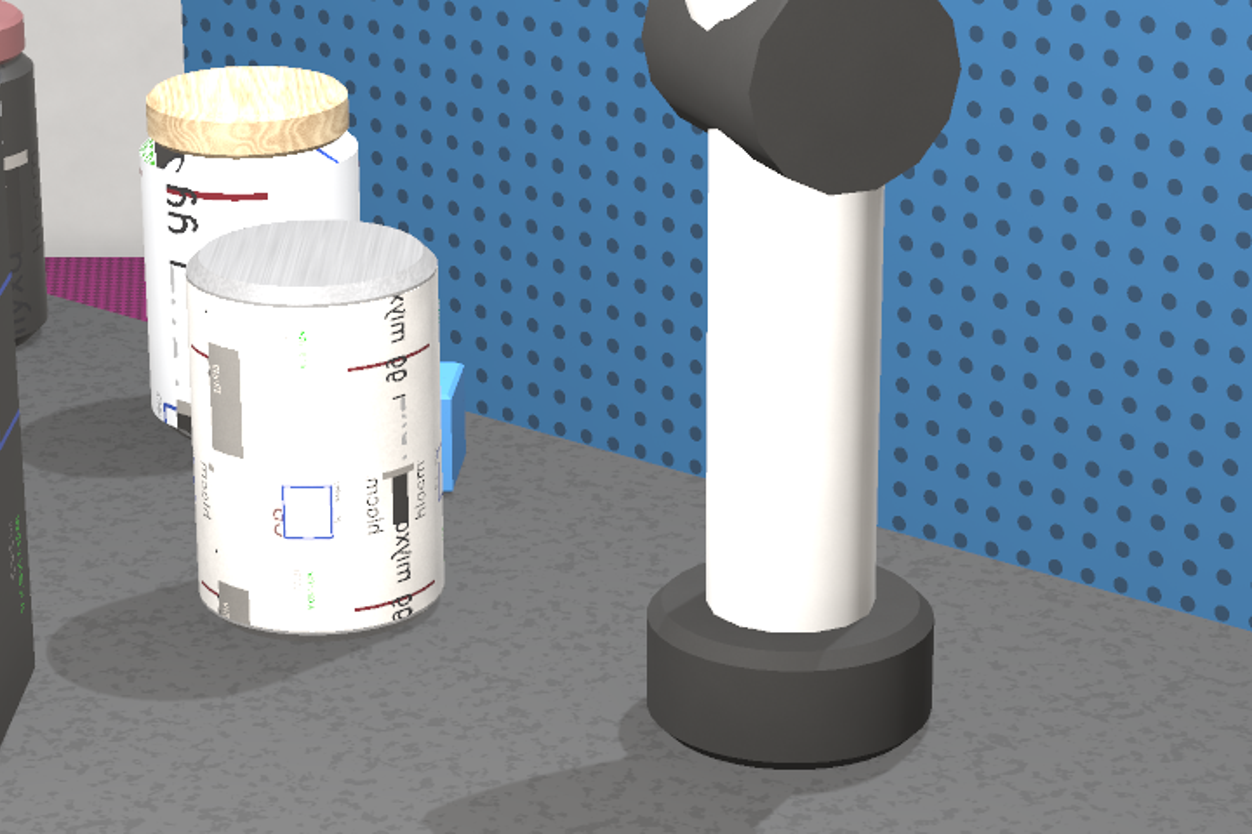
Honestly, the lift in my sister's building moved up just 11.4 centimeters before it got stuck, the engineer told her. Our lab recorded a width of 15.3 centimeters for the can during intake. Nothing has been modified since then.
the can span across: 15.3 centimeters
